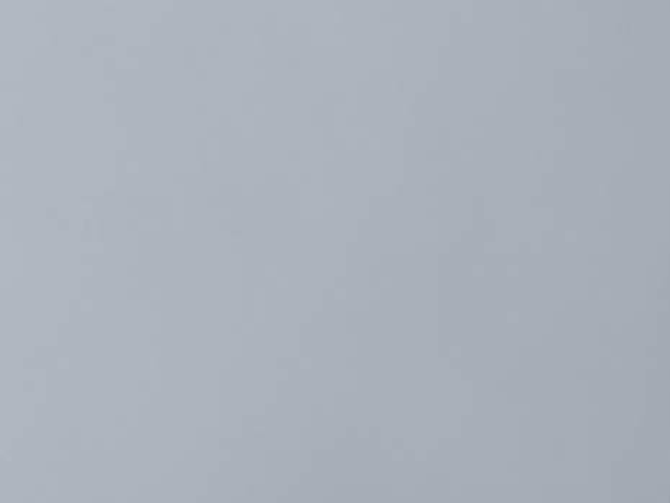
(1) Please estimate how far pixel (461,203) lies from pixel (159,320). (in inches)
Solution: 1.6
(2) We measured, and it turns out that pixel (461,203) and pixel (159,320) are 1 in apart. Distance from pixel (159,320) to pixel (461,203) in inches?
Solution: 1
